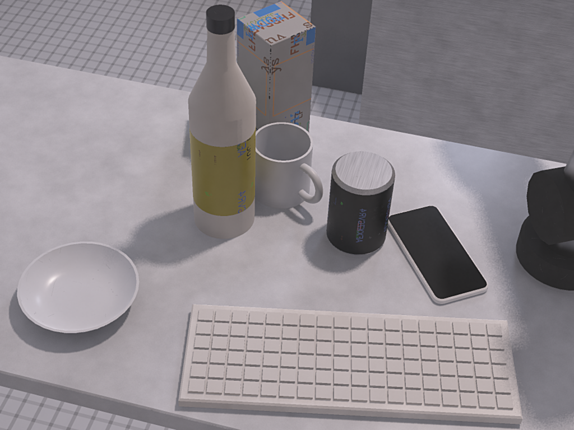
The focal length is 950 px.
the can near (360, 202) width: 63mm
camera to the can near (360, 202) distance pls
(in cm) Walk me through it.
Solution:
Physical size ~ 6.3 cm (given)
Edges: (329, 198), (390, 207)
Apparent size = sqrt((390 - 329)**2 + (207 - 198)**2) = 62 px
Distance from the camera = focal length * physical size / apparent size = 950 * 6.3 / 62 = 96.5 cm
